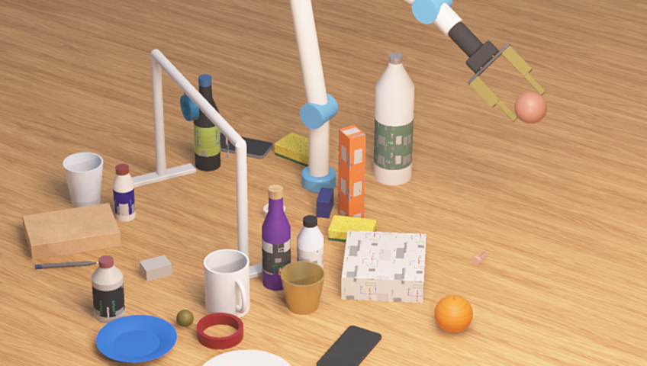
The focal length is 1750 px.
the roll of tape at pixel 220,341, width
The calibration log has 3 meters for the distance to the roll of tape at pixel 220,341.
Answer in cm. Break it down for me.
Distance from the camera = 300.0 cm, as given
Endpoints: (197, 331), (243, 331)
Span in the image = 243 − 197 = 46 px
True span = distance from the camera × span in the image / focal length = 300.0 × 46 / 1750 = 7.9 cm
